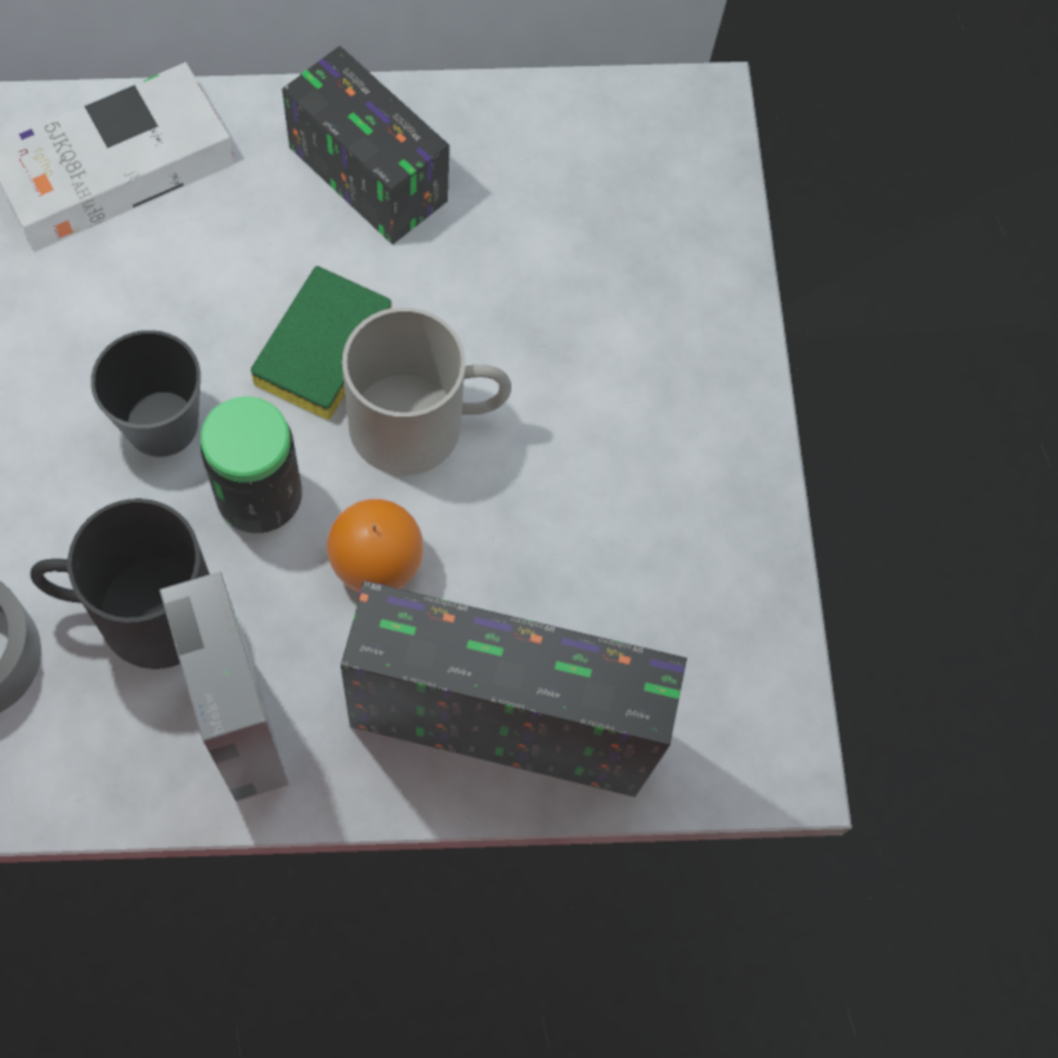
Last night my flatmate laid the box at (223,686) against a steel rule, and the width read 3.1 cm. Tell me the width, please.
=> 3.1 cm
